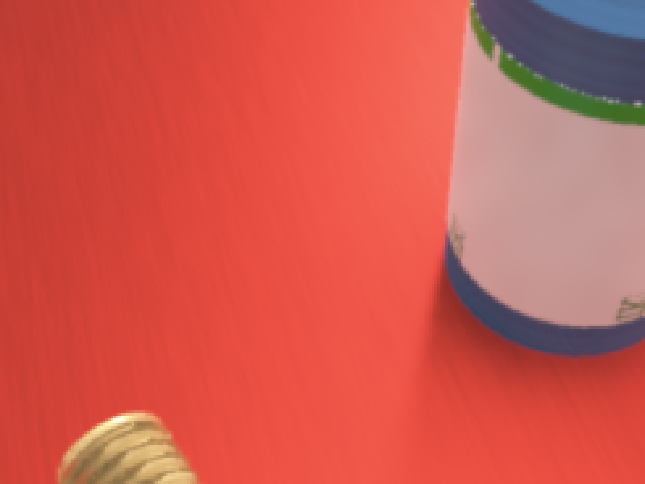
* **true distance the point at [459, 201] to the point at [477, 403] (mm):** 52
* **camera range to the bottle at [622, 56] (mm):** 170
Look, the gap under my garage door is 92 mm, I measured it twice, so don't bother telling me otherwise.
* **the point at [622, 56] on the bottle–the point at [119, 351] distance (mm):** 151
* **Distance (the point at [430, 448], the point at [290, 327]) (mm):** 51
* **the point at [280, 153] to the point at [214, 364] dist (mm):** 76
